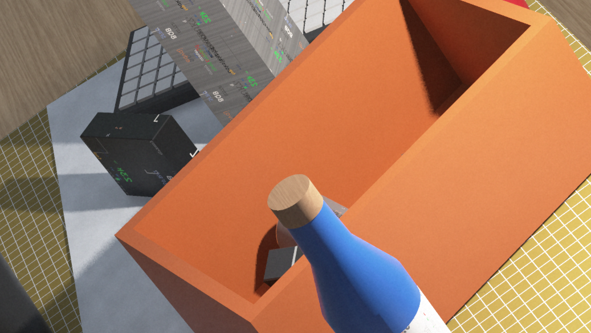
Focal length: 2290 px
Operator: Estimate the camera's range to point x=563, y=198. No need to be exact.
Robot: around 1.6 m
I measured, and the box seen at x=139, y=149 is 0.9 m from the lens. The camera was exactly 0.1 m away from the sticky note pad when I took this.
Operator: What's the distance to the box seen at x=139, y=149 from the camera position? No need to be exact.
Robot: 0.9 m
